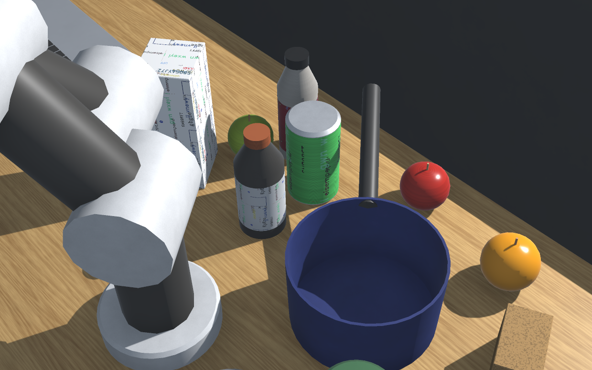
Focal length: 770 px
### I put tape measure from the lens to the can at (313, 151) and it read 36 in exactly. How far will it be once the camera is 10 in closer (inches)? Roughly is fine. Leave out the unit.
26

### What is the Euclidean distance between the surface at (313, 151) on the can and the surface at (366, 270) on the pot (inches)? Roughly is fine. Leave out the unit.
6

